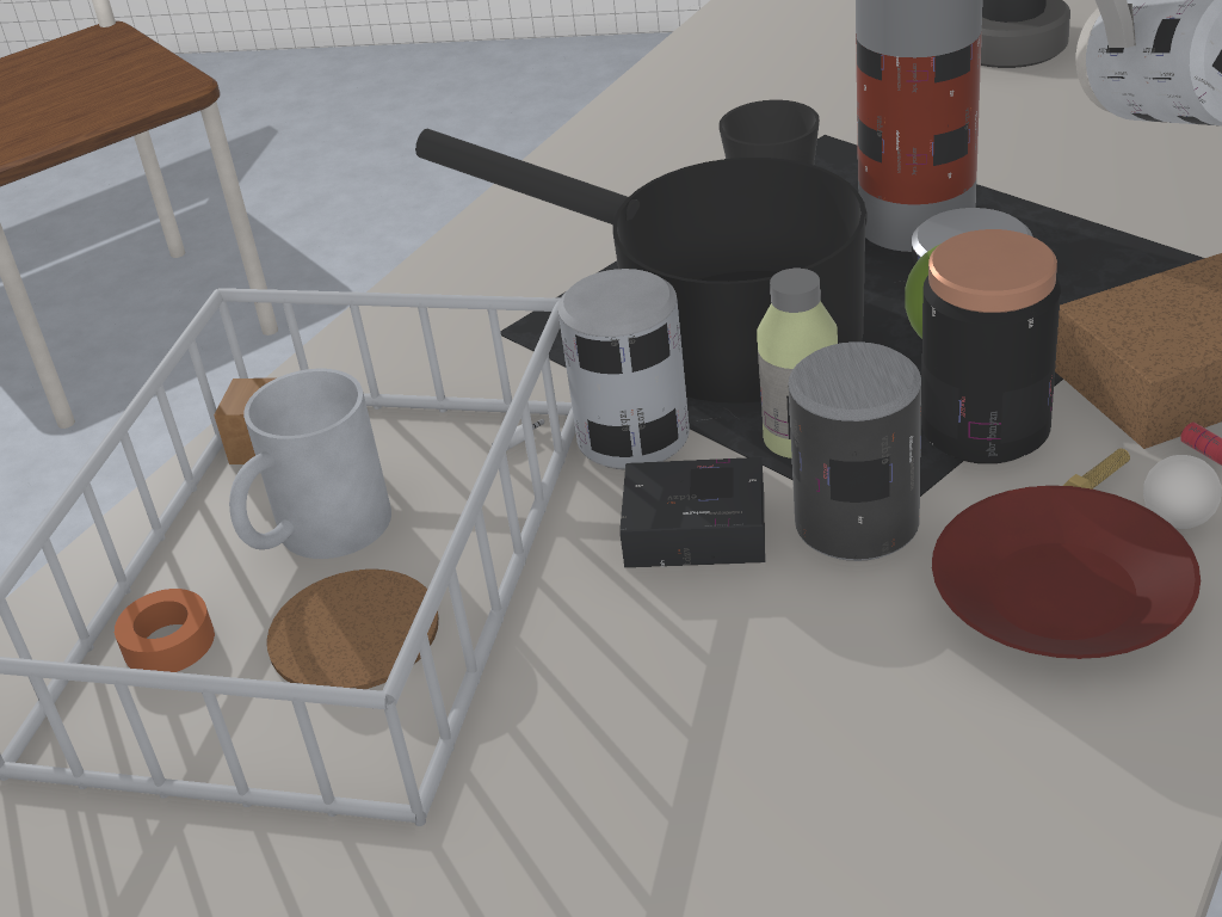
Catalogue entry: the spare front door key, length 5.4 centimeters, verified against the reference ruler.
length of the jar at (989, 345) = 14.2 centimeters.
